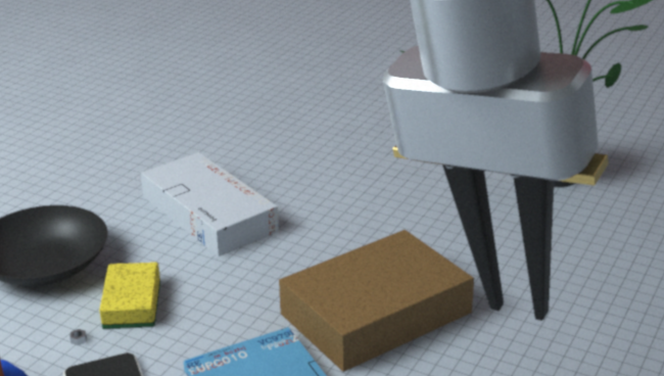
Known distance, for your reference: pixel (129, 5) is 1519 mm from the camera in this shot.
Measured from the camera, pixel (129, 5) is 1519 mm away.
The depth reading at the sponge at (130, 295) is 864 mm.
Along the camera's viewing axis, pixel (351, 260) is 879 mm out.
